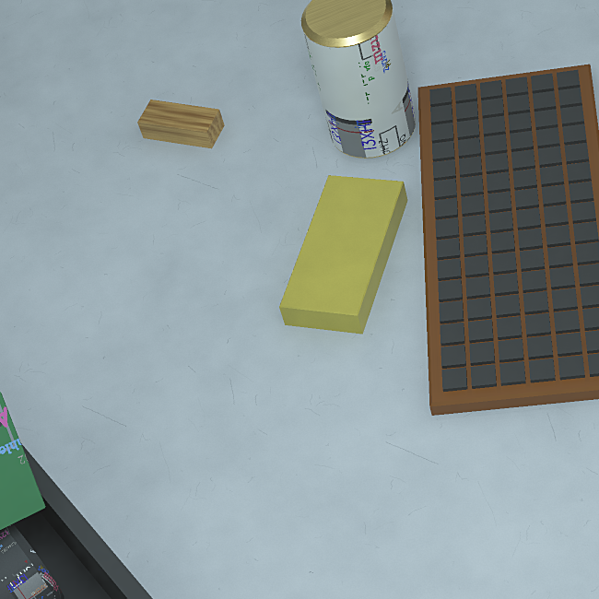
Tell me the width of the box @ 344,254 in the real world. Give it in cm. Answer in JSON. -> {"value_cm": 6}
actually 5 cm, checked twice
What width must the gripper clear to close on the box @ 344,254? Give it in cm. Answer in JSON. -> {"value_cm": 5}
